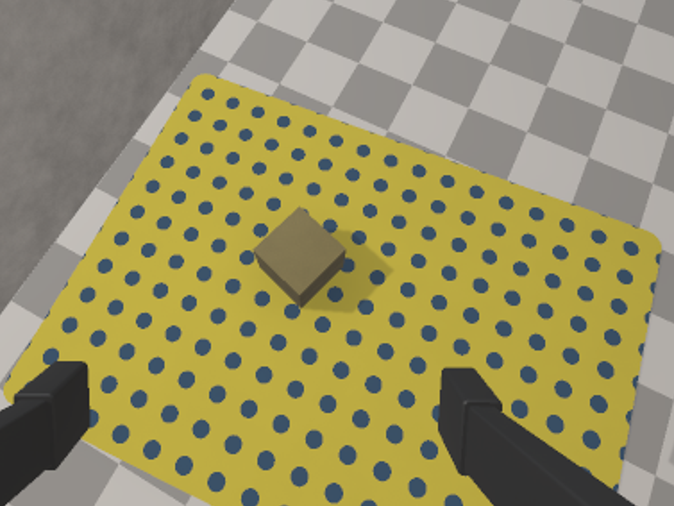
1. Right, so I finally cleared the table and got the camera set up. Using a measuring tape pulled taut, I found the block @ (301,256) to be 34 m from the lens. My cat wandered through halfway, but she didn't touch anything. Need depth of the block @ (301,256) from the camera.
About 34 centimetres, going by the photo. Is 34 m a typo?
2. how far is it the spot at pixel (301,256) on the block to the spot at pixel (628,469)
27 centimetres.
